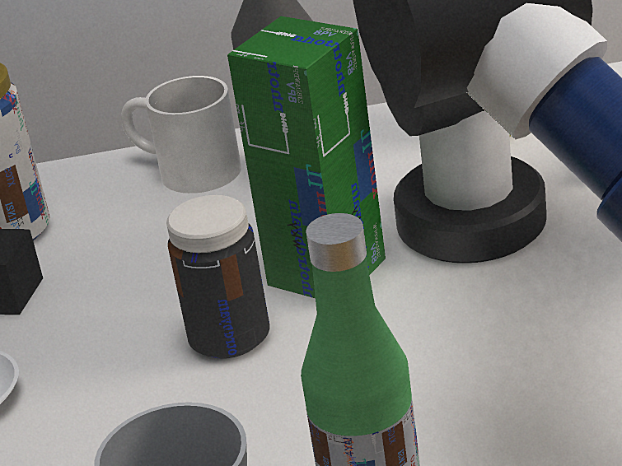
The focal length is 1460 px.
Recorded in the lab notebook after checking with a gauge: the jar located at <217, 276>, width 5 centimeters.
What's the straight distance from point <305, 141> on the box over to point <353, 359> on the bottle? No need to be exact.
24 centimeters
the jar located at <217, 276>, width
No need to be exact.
5 centimeters
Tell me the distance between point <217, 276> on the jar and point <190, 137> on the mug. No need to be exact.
21 centimeters
